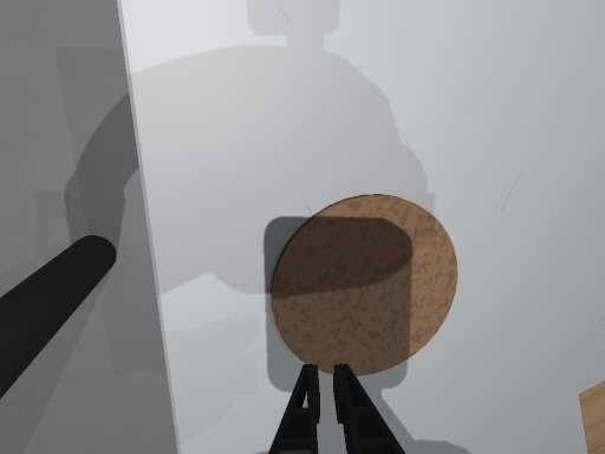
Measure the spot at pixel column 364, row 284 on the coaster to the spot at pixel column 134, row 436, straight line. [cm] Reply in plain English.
Taking depth into account, the spot at pixel column 364, row 284 on the coaster and the spot at pixel column 134, row 436 are 101.9 cm apart.
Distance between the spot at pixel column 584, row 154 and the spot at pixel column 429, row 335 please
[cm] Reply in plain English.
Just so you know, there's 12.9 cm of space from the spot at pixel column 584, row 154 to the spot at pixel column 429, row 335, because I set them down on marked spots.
The spot at pixel column 584, row 154 and the spot at pixel column 429, row 335 are 12.9 cm apart.
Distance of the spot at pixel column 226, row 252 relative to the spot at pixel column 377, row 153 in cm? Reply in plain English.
Taking depth into account, the spot at pixel column 377, row 153 and the spot at pixel column 226, row 252 are 8.6 cm apart.
